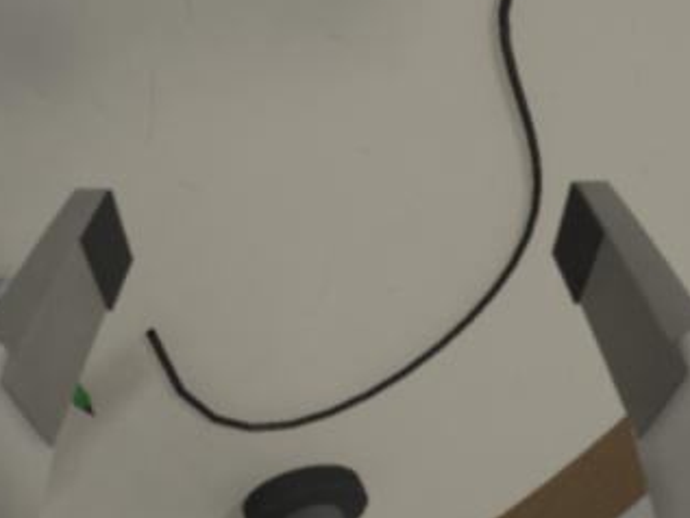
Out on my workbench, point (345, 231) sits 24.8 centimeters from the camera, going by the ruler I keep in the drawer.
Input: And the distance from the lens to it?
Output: 24.8 centimeters
